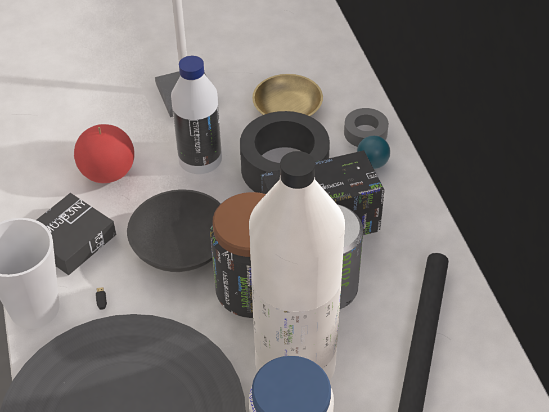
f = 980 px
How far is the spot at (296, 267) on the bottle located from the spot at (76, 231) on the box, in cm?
38.6

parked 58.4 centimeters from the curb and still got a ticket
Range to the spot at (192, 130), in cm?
120.6

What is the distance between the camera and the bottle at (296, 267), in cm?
87.7

